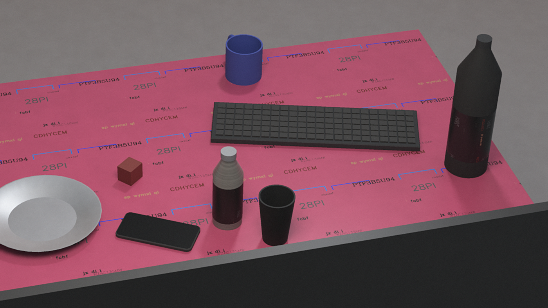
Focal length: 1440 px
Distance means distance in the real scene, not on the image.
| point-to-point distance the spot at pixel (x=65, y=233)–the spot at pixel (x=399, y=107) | 0.8m |
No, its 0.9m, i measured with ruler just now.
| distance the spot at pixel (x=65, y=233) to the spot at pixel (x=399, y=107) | 0.9m |
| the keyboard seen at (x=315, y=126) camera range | 3.37m |
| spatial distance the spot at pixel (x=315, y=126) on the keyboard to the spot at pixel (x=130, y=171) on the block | 0.47m |
